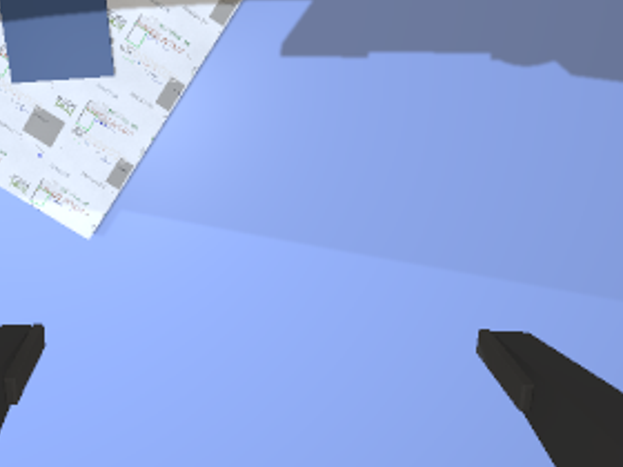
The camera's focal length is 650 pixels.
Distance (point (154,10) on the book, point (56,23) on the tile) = 0.056m
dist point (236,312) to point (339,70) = 0.17m
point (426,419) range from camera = 0.478m
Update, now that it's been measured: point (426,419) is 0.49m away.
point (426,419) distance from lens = 0.49m
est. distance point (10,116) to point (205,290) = 0.169m
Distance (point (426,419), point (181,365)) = 0.179m
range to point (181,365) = 0.454m
